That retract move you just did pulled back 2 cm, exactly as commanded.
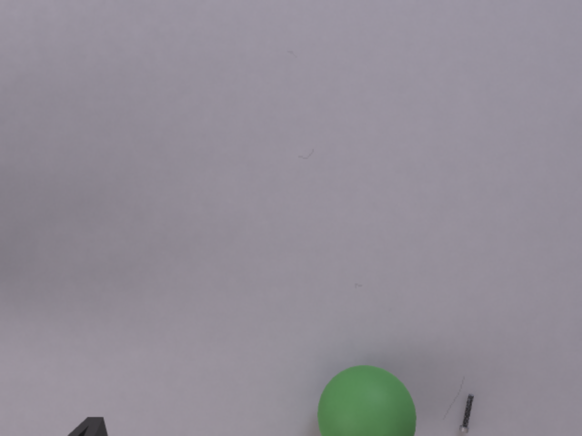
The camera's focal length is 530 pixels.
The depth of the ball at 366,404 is 21.8 cm.
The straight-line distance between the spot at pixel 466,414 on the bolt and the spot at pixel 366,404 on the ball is 8 cm.
